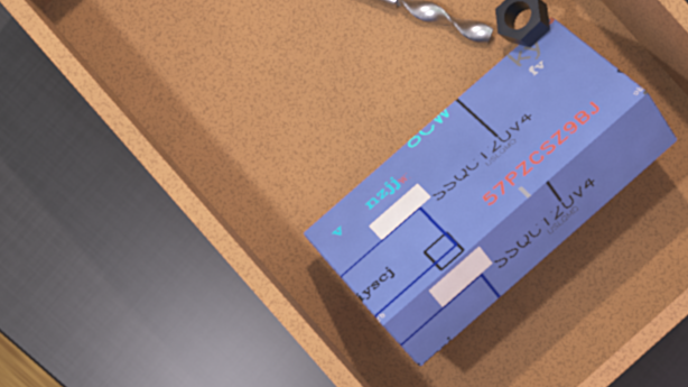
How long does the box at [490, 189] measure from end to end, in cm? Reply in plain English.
I'd say 18.1 cm.
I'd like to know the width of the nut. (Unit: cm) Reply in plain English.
2.8 cm or so.
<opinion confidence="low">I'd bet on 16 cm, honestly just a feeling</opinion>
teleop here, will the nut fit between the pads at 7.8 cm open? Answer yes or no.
Yes.
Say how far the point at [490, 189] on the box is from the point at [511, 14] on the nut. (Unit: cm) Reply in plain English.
About 11.2 cm.
